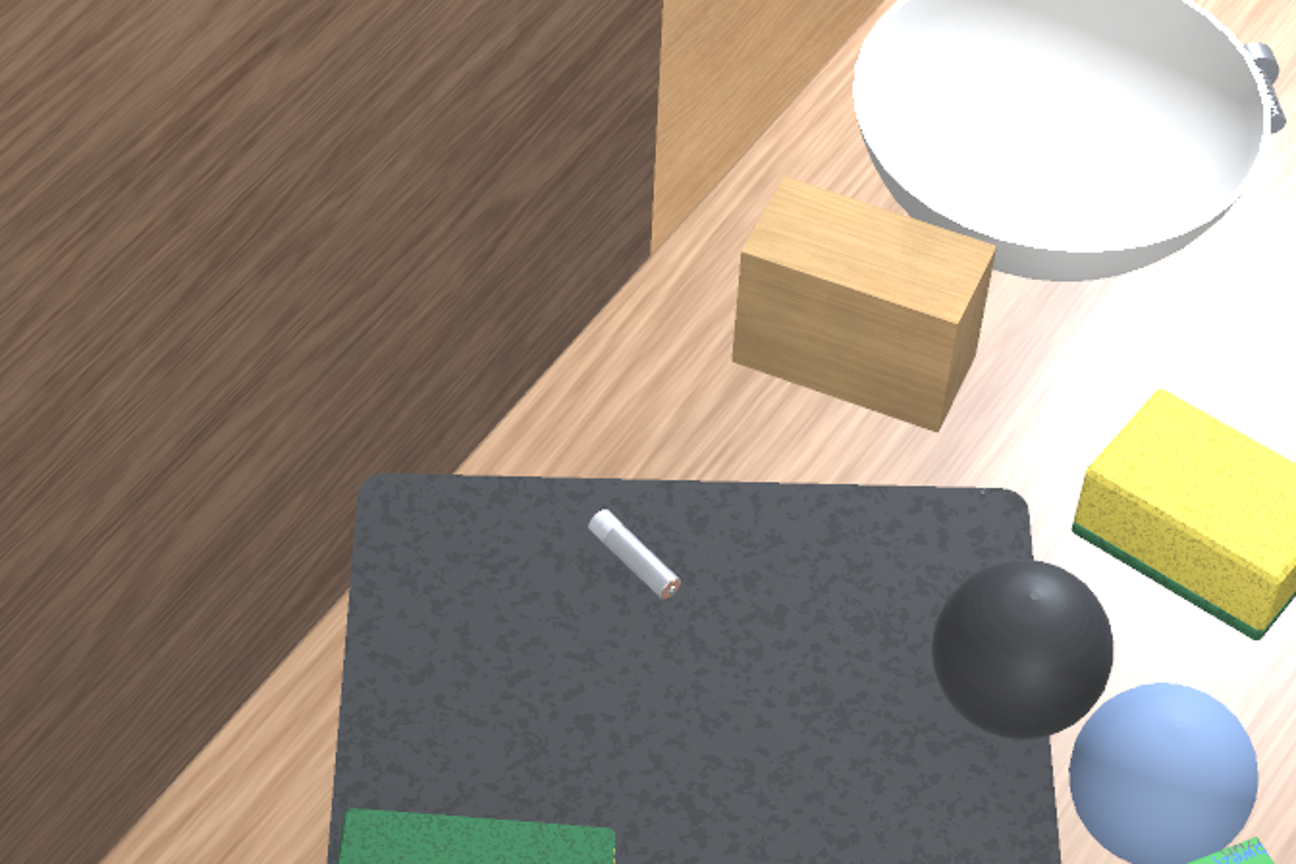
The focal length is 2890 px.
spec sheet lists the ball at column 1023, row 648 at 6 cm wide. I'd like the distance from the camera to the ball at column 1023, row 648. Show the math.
Real size: about 6.0 cm, as given
Edges: (959, 585), (1087, 713)
Size in pixels = sqrt((1087 - 959)^2 + (713 - 585)^2) = 181 px
Distance = focal length * real size / size in pixels = 2890 * 6.0 / 181 = 95.8 cm
